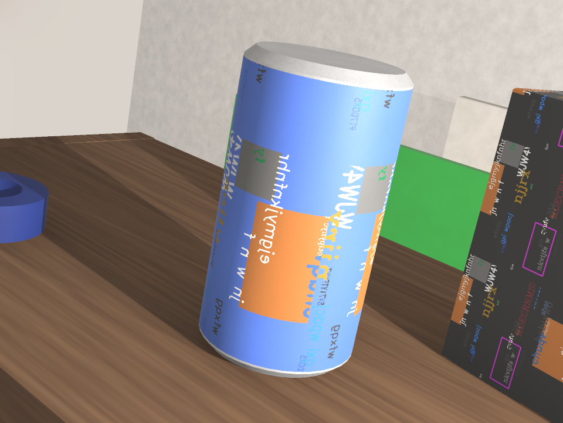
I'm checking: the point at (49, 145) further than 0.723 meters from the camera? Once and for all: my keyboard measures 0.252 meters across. No.
